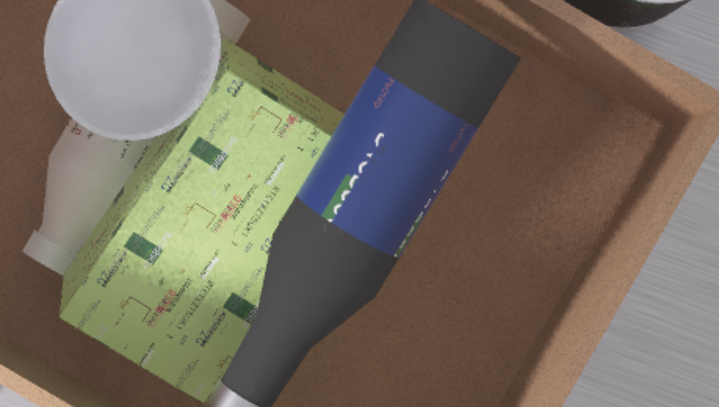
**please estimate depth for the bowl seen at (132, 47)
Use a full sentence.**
The depth of the bowl seen at (132, 47) is 125.1 cm.

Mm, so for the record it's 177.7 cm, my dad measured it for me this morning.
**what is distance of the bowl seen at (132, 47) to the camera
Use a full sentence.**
The camera sees the bowl seen at (132, 47) at a depth of 177.7 cm.

